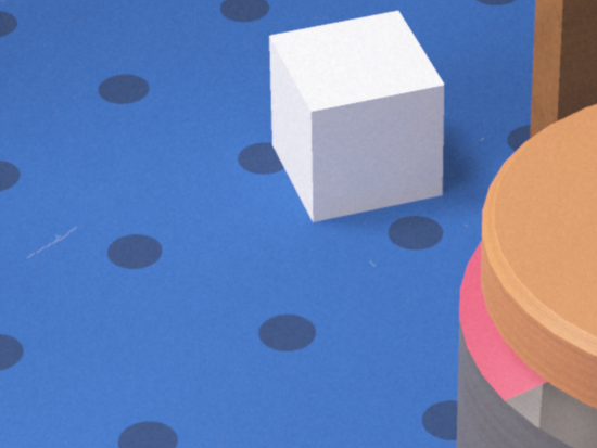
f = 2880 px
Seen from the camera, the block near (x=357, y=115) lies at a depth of 0.66 m.
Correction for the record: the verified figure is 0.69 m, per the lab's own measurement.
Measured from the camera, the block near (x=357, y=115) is 0.69 m away.
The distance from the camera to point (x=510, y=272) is 0.5 m.
